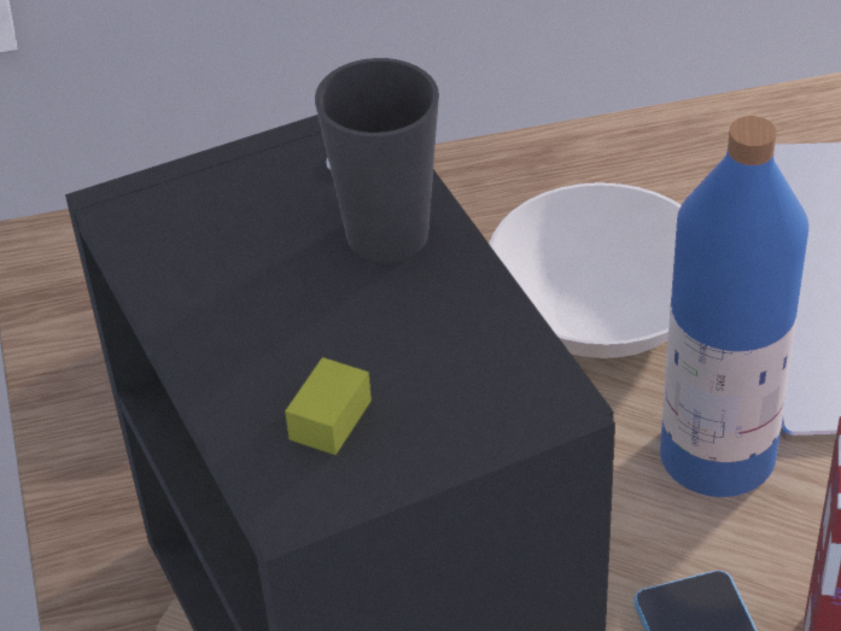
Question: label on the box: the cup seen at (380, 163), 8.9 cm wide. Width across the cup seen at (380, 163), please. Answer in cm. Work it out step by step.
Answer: True size = 8.9 cm (your figure)
So the width is 8.9 cm.
